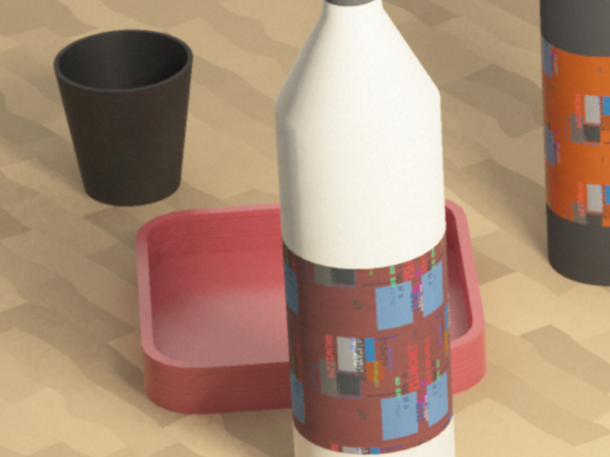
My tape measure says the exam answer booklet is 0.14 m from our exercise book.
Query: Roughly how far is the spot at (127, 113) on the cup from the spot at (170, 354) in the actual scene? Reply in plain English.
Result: Straight line: 0.19 m.
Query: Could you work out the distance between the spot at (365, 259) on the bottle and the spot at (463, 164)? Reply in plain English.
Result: Approximately 0.44 m.
